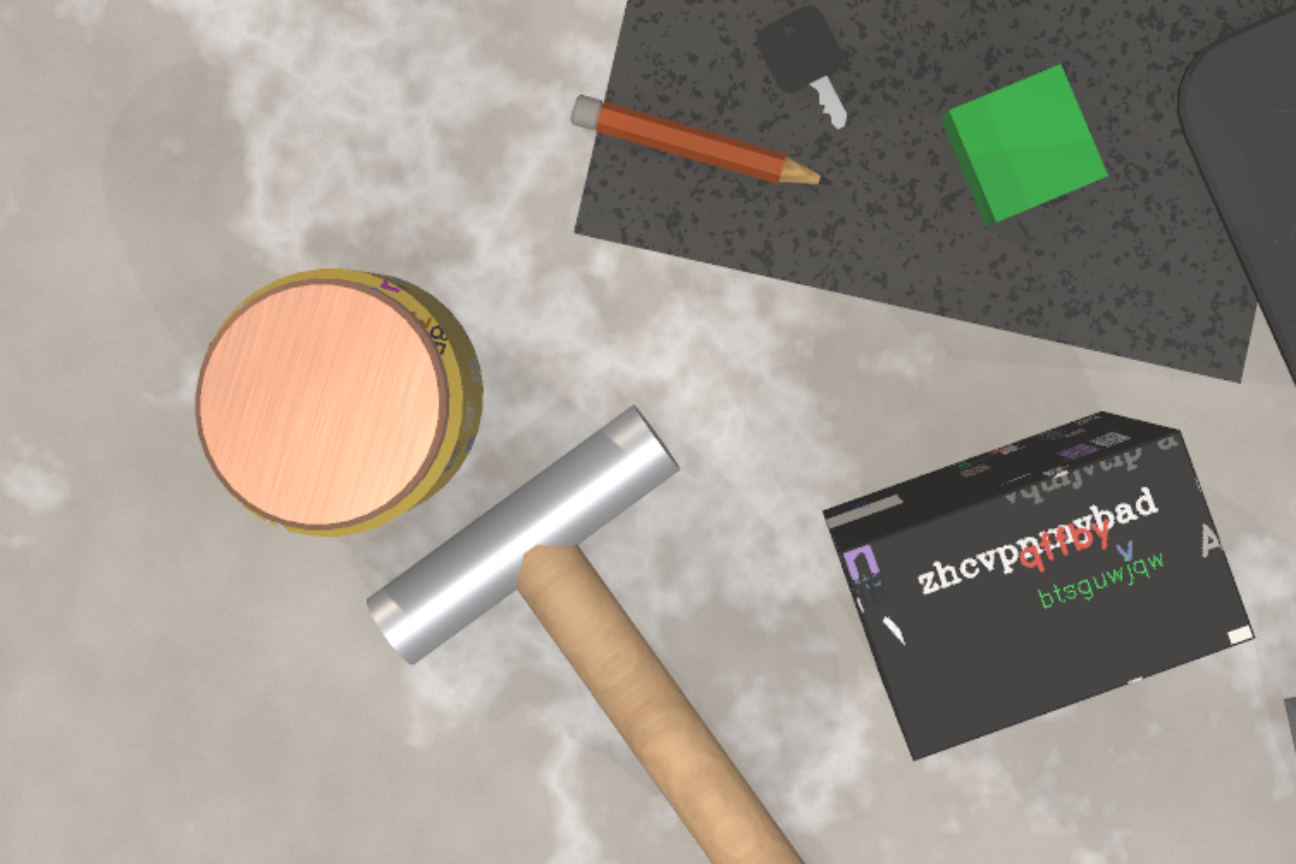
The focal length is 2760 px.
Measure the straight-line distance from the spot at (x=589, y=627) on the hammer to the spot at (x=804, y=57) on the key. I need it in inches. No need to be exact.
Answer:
~8 inches.
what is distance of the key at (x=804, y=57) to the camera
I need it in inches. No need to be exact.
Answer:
~37 inches.
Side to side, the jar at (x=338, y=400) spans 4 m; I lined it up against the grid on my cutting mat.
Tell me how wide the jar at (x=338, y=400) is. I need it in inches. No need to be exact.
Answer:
Roughly 4 inches. The 4 m figure must have the wrong number or unit.
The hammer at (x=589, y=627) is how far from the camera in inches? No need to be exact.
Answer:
~36 inches.
